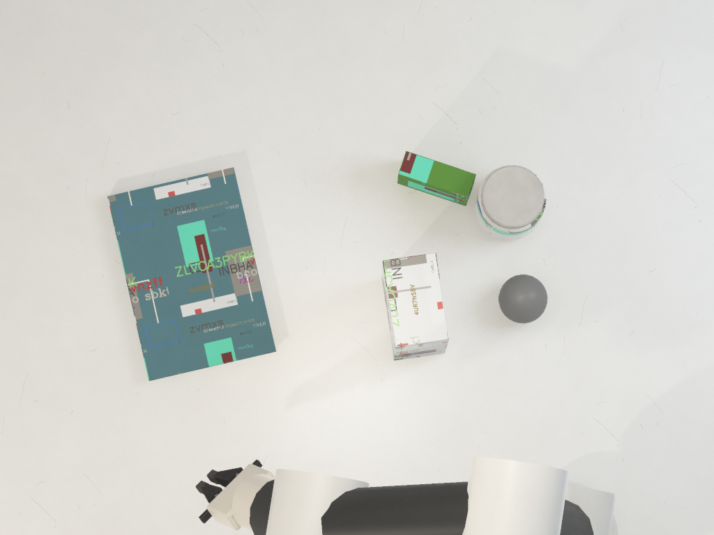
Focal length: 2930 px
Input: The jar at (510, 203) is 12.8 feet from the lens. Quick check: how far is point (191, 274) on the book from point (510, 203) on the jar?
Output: roughly 1.5 feet
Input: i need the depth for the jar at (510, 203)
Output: 12.8 feet
